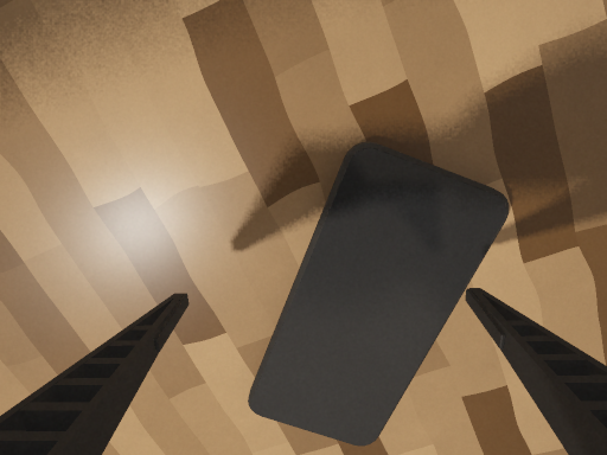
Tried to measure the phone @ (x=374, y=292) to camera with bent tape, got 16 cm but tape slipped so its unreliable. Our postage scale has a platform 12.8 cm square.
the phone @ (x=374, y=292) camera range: 17 cm
